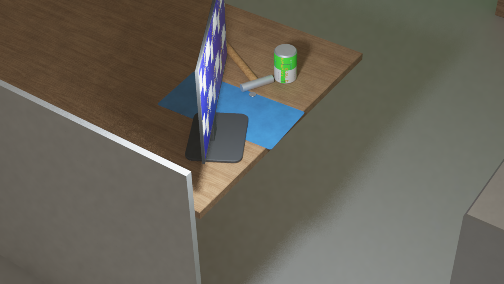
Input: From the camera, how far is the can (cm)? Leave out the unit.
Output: 272
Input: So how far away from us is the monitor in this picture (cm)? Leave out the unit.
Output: 230
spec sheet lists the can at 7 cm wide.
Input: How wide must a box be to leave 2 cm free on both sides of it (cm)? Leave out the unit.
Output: 11
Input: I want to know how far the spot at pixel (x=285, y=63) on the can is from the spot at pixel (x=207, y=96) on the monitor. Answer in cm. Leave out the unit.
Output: 48
